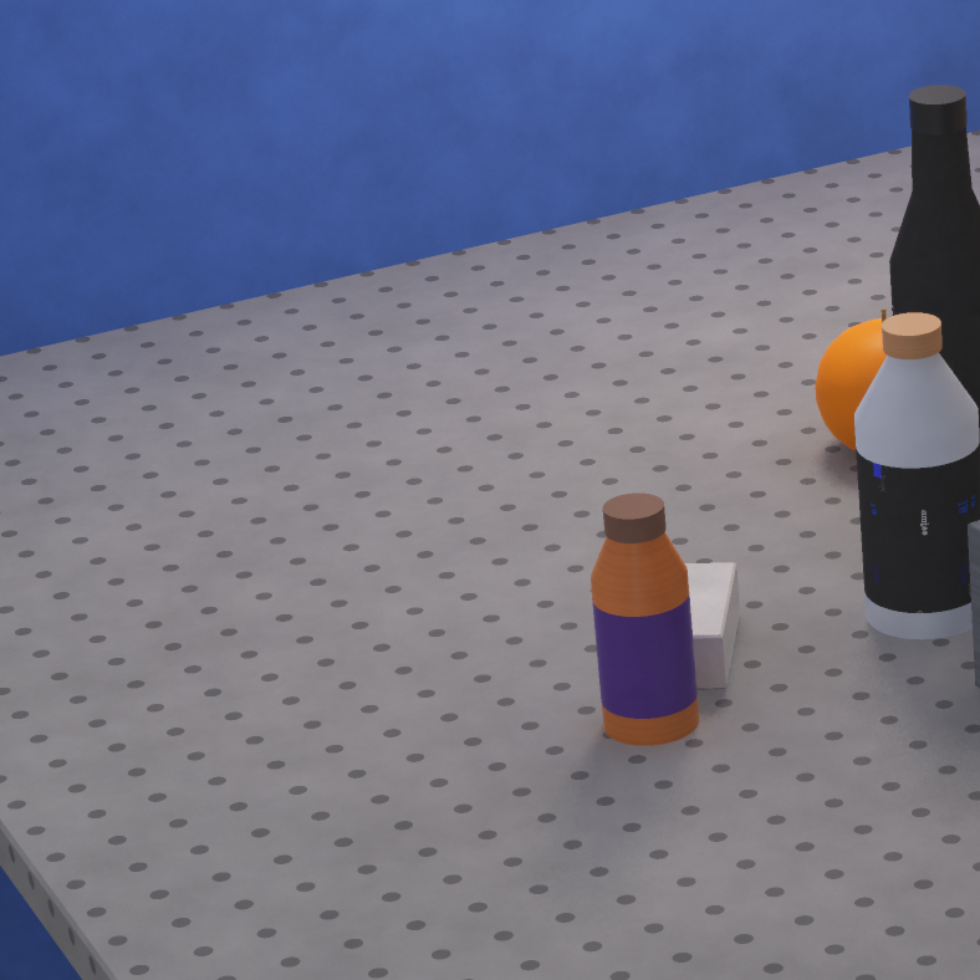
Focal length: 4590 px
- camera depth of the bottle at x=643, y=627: 2.23 m
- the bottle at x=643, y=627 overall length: 0.13 m
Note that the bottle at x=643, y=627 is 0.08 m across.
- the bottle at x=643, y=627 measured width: 0.08 m
